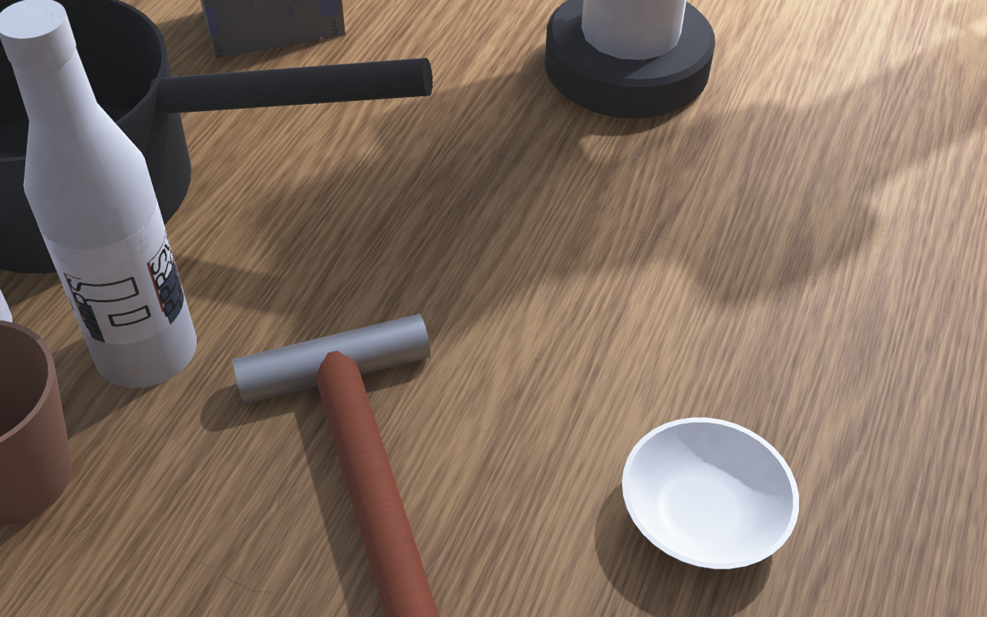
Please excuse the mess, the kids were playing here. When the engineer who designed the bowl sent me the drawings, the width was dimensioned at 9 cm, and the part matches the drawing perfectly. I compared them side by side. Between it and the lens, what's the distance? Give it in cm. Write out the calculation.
Physical size: about 9.0 cm (from the question)
Endpoints: (623, 493), (798, 493)
Apparent size = 798 - 623 = 175 px
Focal length: about 1140 px
Distance = focal length * physical size / apparent size = 1140 * 9.0 / 175 = 58.6 cm
